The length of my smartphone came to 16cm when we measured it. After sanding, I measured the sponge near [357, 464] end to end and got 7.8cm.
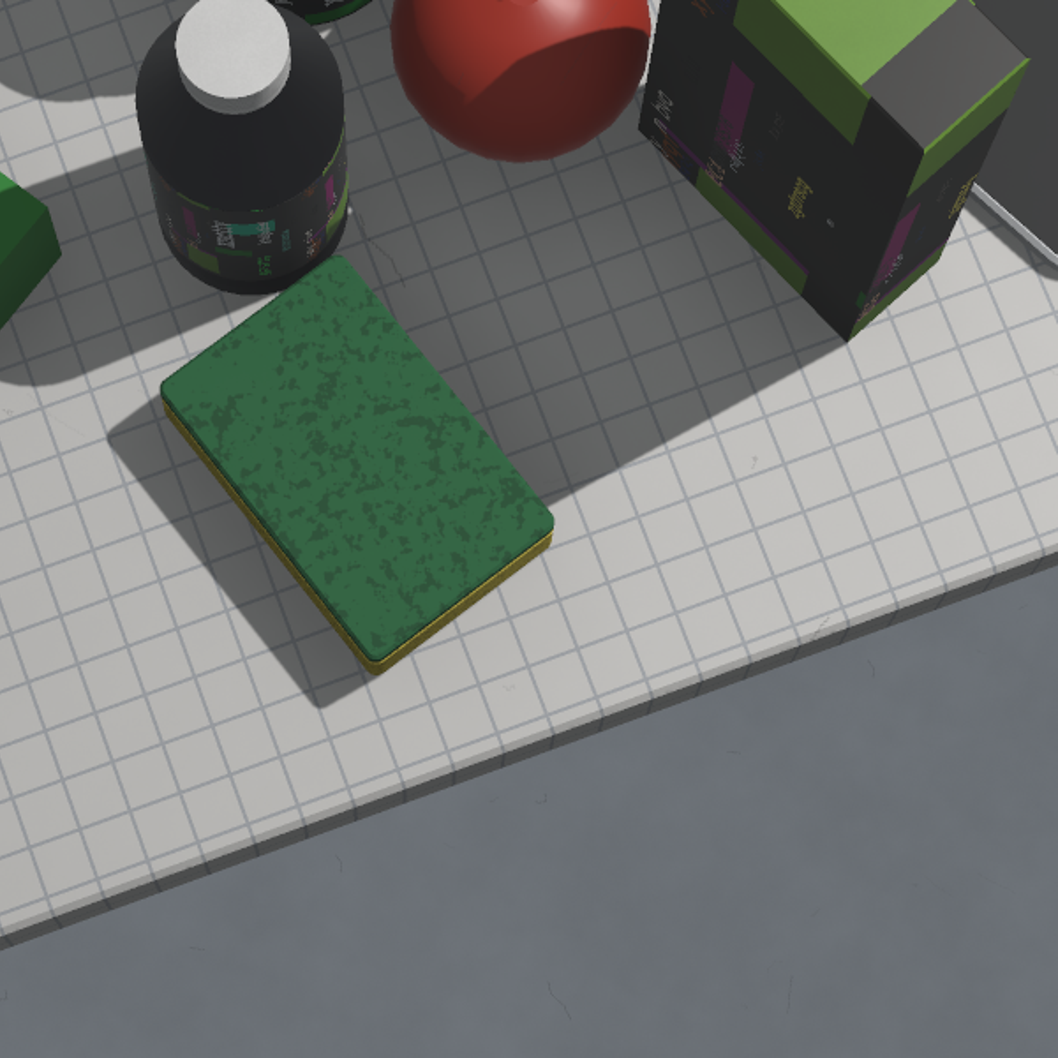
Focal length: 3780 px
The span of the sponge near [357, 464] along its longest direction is 7.8cm.
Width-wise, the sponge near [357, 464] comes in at 5.1cm.
